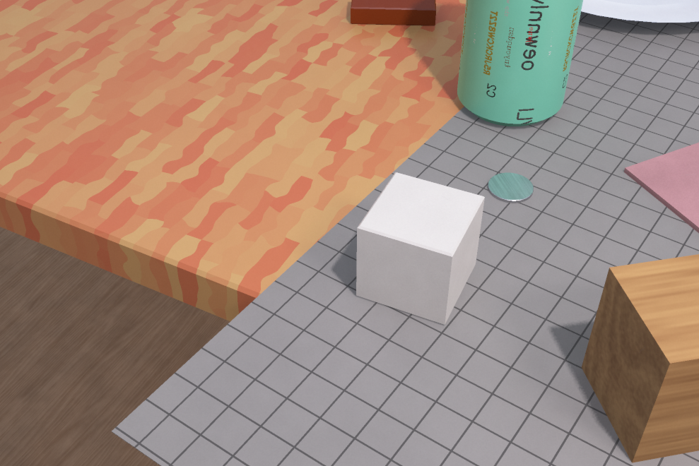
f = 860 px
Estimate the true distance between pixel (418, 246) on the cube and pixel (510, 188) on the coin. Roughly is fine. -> roughly 0.12 m
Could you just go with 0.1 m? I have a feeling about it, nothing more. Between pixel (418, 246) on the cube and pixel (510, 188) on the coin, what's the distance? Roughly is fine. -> roughly 0.12 m
